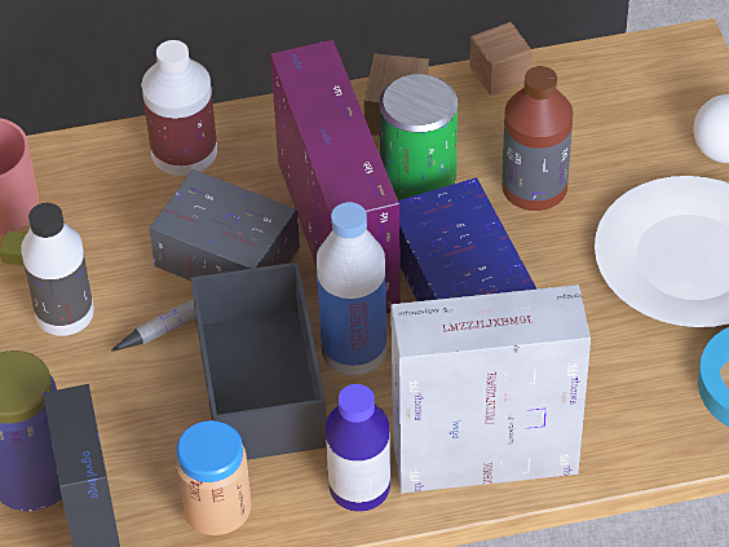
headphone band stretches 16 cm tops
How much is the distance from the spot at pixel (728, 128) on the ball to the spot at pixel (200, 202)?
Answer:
51 cm.
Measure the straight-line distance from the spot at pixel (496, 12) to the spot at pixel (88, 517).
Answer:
106 cm.
